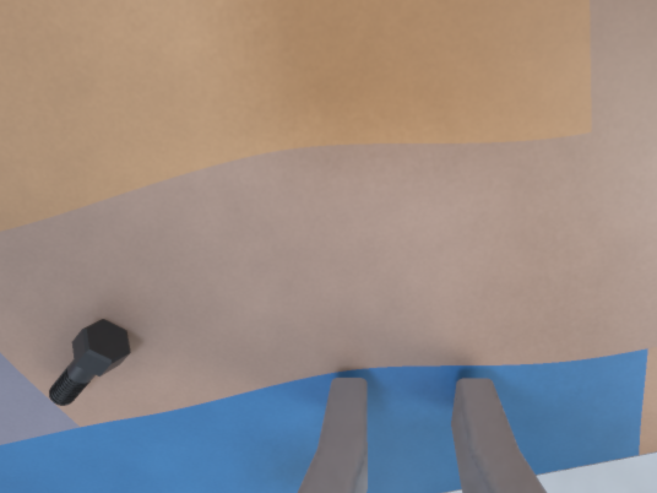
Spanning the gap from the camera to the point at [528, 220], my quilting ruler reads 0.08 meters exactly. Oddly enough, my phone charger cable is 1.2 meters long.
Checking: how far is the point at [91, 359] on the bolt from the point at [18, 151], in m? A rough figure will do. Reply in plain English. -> The Euclidean distance from the point at [91, 359] on the bolt to the point at [18, 151] measures 0.04 meters.
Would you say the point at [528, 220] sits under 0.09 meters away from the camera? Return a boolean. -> true
